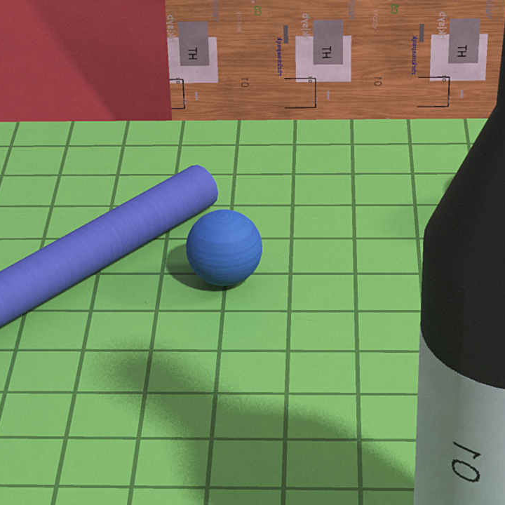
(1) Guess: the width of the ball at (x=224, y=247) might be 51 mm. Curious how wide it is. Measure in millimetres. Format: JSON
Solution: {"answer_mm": 39}
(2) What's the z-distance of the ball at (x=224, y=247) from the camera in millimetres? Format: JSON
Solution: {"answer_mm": 878}
